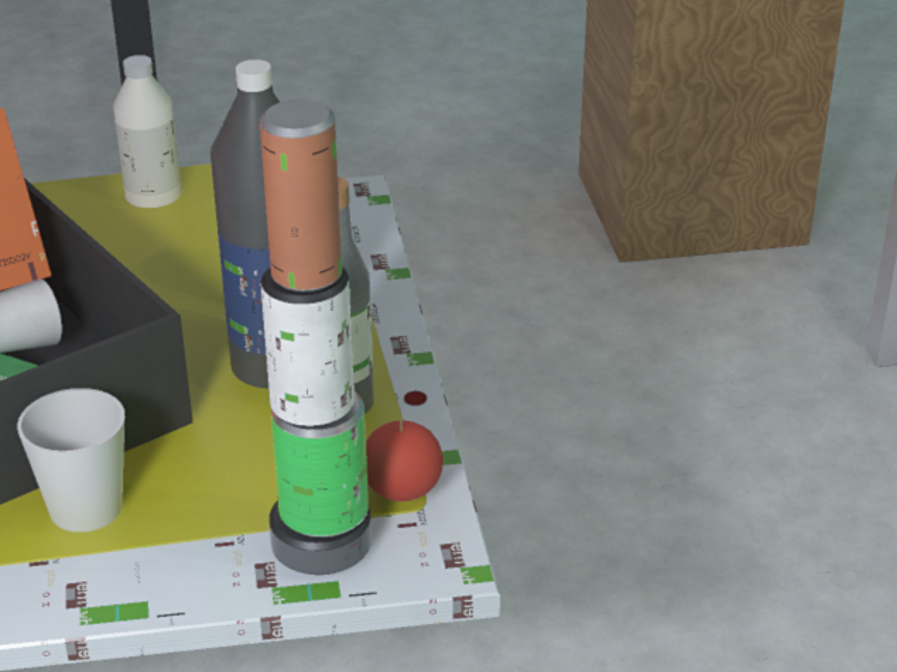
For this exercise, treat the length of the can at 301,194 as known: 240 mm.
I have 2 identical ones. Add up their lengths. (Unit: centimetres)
48 cm
